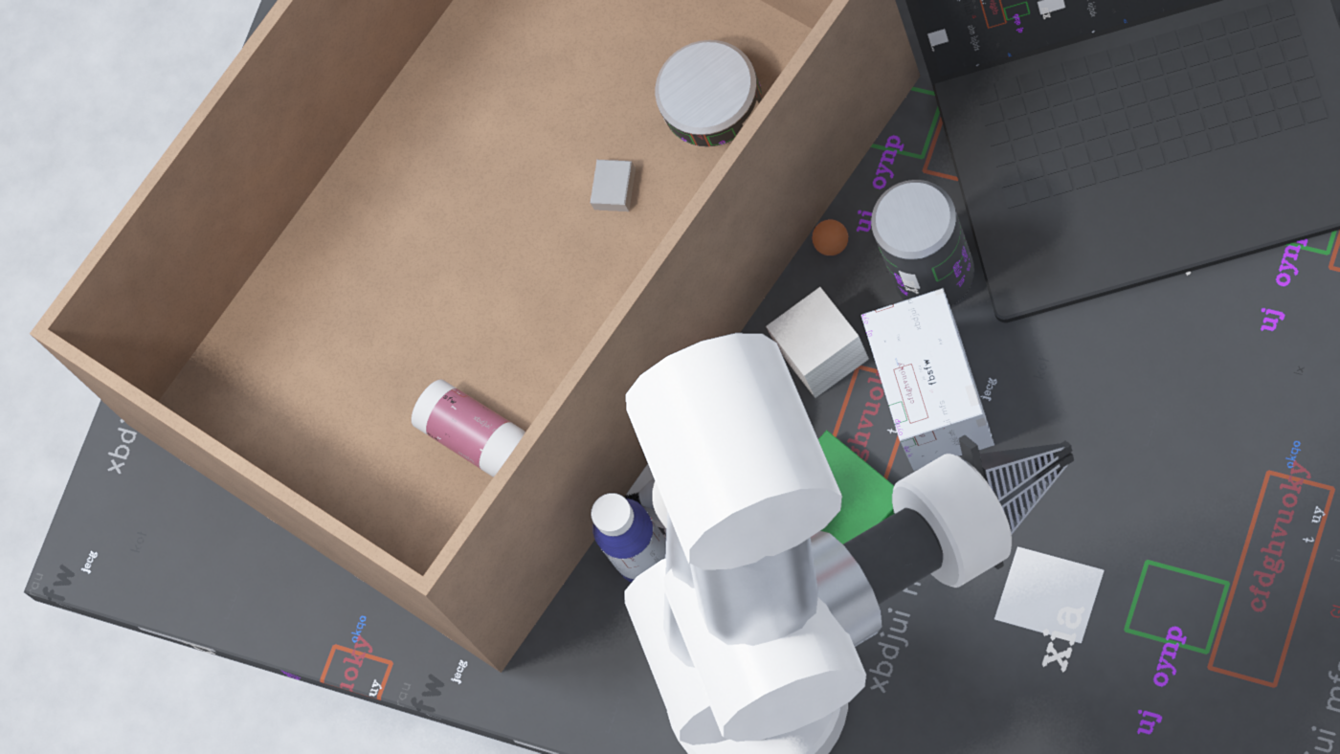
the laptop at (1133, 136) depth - 9 ft
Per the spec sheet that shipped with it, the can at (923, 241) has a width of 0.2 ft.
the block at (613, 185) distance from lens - 8.9 ft
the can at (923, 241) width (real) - 0.2 ft
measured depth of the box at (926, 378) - 8.3 ft
